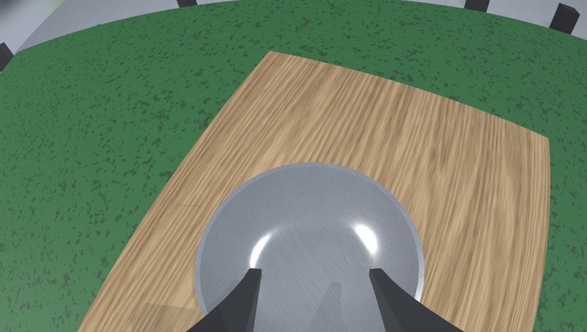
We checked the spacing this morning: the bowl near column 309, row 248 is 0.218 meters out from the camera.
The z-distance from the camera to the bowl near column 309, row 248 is 0.218 meters.
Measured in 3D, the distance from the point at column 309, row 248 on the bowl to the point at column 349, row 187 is 0.053 meters.
